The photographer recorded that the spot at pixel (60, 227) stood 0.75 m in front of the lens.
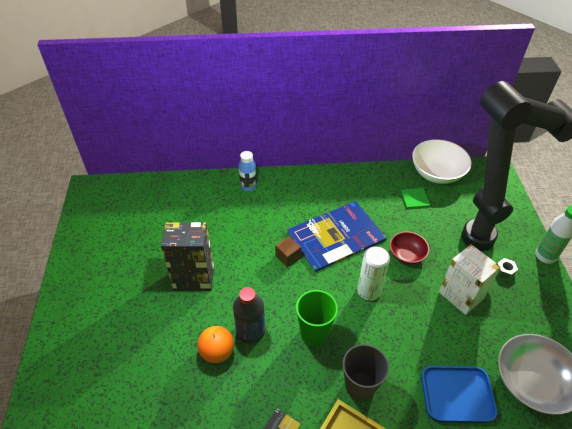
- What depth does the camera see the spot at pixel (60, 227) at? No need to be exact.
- It's 0.75 m away.
